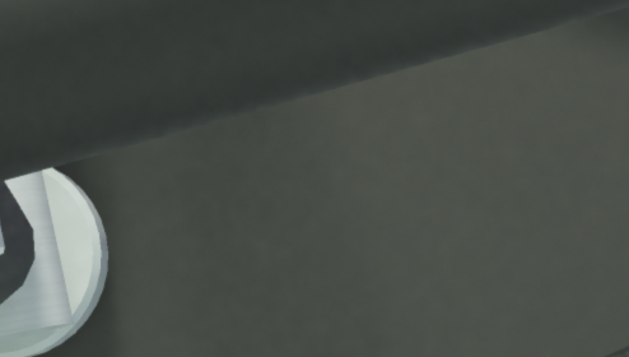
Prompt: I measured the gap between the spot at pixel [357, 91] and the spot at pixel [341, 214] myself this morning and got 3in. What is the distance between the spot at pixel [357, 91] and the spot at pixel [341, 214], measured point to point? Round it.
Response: 3in

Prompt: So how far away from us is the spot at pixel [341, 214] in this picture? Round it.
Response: 50in

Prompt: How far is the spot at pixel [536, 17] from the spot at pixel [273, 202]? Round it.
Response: 27in

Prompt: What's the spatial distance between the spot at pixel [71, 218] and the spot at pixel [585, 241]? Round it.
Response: 12in

